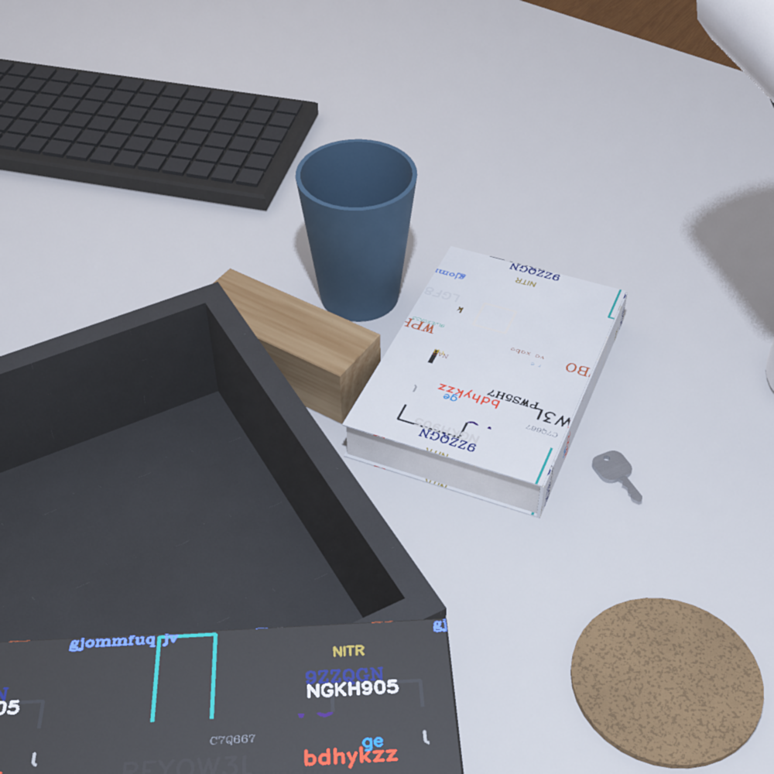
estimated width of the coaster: 9 cm
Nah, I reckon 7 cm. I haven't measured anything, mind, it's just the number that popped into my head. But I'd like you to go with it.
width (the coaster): 9 cm
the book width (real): 12 cm
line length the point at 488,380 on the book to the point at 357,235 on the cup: 12 cm
